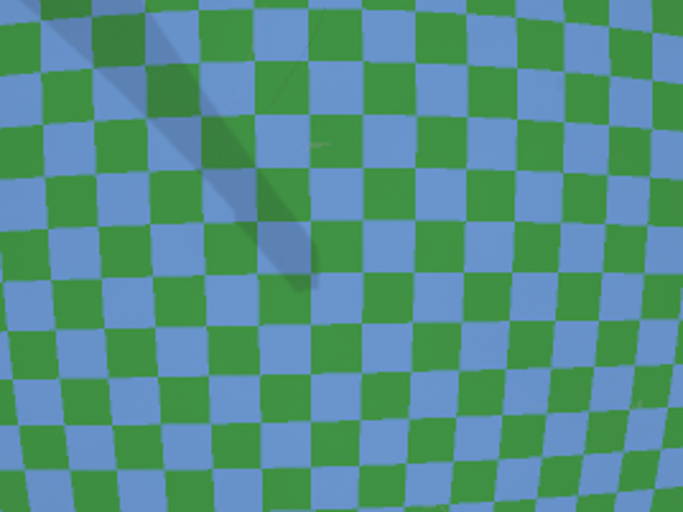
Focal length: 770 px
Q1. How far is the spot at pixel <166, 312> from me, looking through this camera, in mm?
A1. 198 mm.

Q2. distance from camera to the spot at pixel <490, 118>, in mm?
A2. 200 mm.

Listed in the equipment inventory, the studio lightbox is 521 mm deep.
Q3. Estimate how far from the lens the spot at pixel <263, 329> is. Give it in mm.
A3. 202 mm.

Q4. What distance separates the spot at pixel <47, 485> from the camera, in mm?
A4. 201 mm.

